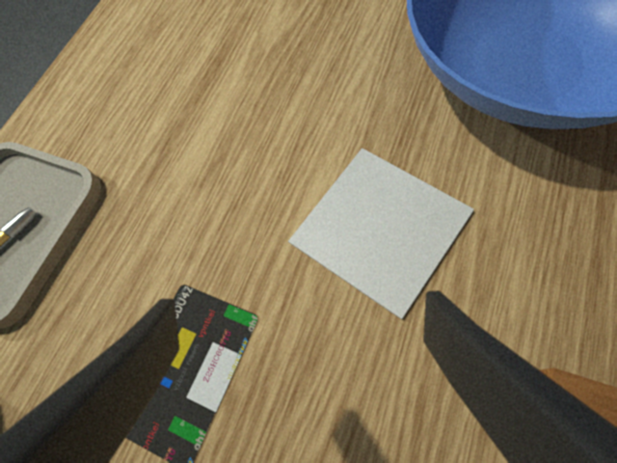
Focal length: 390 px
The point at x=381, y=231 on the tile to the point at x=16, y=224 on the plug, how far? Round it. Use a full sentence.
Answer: Measured point to point, the point at x=381, y=231 on the tile and the point at x=16, y=224 on the plug are 24 cm apart.
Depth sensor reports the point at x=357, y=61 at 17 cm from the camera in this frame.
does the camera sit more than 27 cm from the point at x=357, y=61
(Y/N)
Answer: N
